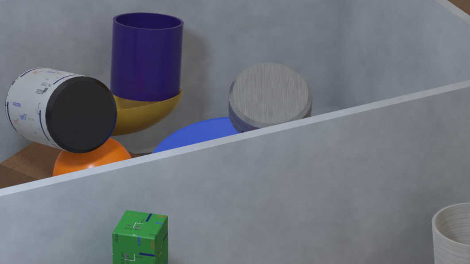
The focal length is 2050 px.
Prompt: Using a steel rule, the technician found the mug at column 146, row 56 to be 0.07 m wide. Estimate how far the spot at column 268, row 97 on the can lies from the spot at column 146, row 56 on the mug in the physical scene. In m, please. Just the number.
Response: 0.14

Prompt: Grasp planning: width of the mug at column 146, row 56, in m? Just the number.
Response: 0.07

